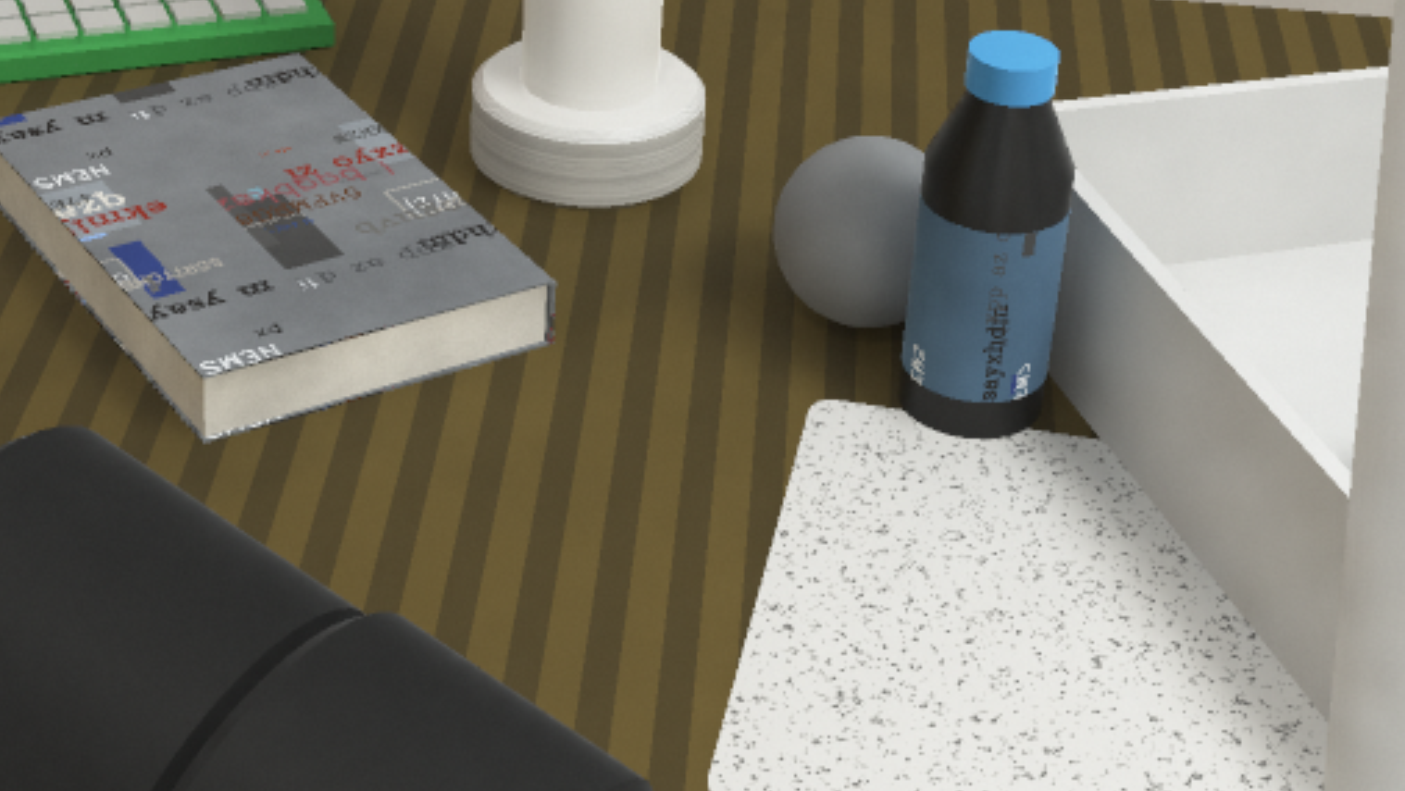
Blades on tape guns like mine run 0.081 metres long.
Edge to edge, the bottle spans 0.049 metres.
